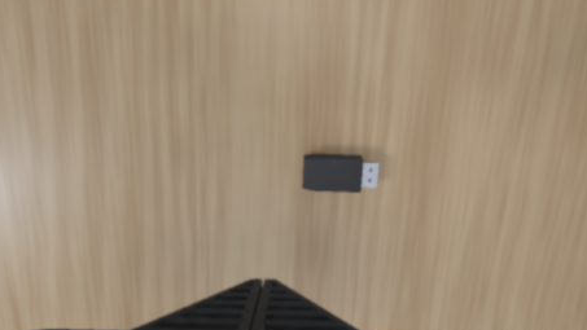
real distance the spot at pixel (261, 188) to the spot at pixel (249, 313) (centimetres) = 14.9
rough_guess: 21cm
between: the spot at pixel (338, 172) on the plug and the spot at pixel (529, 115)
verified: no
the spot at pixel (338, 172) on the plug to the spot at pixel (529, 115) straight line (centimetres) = 10.8
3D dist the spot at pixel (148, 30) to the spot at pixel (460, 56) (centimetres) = 16.5
